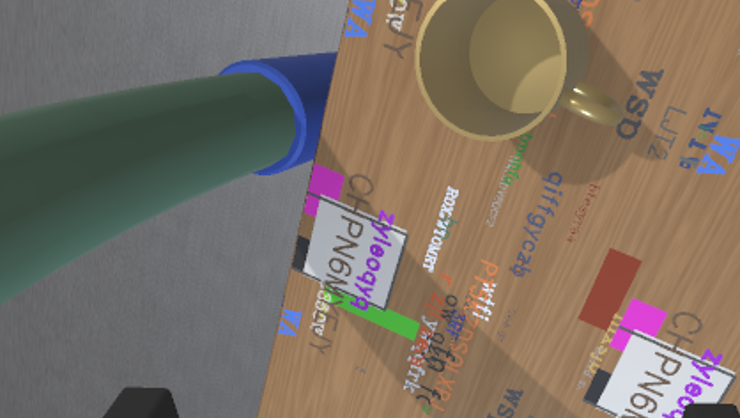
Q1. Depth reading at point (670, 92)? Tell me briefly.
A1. Point (670, 92) is at a depth of 41.2 cm.

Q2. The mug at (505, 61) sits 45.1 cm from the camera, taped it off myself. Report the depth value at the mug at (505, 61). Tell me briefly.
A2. The z-distance from the camera to the mug at (505, 61) is 45.1 cm.

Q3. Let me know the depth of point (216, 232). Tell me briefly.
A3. The z-distance from the camera to point (216, 232) is 141.2 cm.

